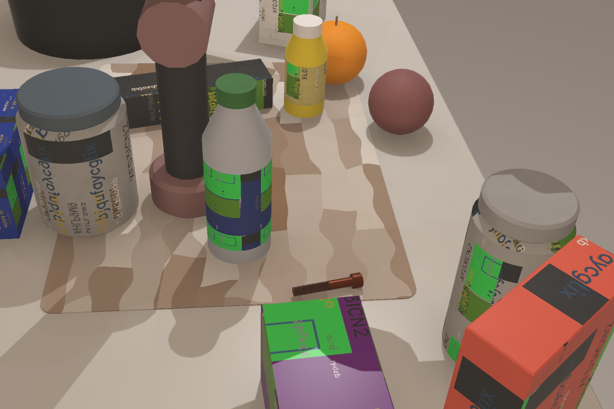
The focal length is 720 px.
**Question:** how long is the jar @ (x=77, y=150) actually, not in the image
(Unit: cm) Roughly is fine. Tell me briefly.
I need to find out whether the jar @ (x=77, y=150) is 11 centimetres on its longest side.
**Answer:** Approximately 14 centimetres.

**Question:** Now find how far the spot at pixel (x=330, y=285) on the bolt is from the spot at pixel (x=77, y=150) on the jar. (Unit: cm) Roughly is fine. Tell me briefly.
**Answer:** Close to 22 centimetres.

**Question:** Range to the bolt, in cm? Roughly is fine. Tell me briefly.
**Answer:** 58 centimetres from the camera.

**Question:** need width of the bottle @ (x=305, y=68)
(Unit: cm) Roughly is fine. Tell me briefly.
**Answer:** About 4 centimetres.

